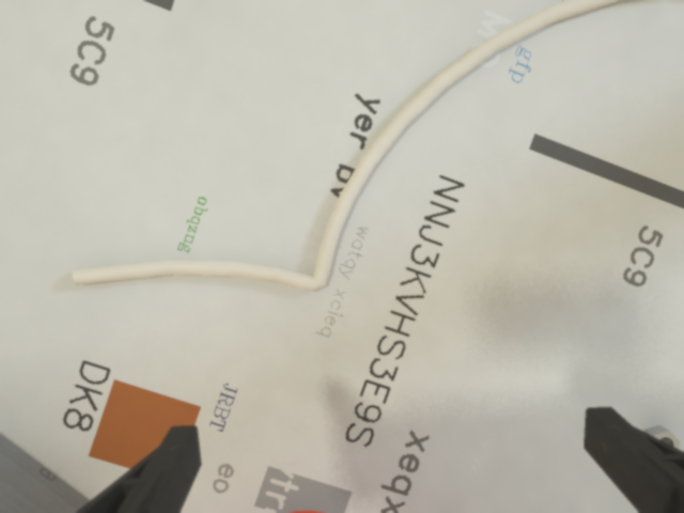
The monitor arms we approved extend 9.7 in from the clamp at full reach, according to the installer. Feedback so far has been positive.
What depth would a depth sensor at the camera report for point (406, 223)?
8.5 in
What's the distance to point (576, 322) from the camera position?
8.8 in
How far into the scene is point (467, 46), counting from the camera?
8.3 in
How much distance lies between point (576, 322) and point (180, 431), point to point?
7.1 in
